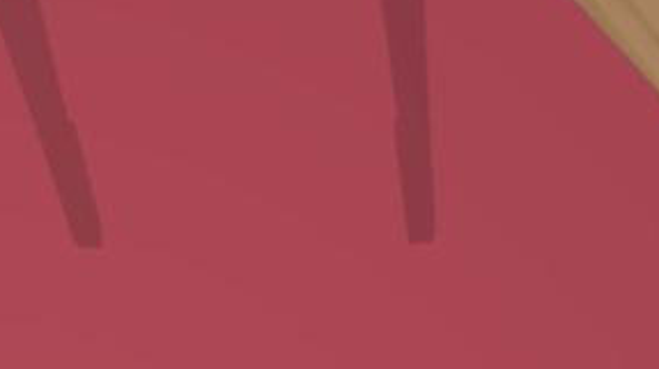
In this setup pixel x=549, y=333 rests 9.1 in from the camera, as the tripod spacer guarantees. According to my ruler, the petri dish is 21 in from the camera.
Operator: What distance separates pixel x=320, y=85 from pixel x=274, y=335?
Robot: 2.5 in
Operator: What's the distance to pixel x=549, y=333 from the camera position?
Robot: 9.1 in
